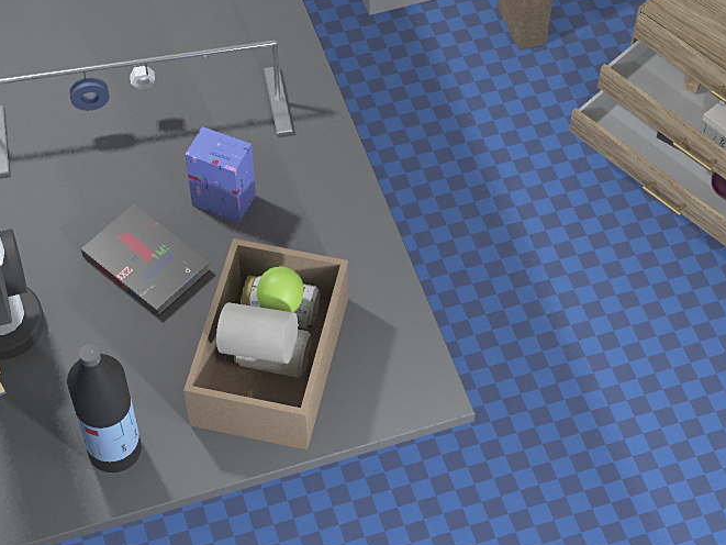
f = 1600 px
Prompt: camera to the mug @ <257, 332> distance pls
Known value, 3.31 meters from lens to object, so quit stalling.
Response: 3.31 meters

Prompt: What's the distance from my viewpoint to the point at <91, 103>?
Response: 3.75 meters

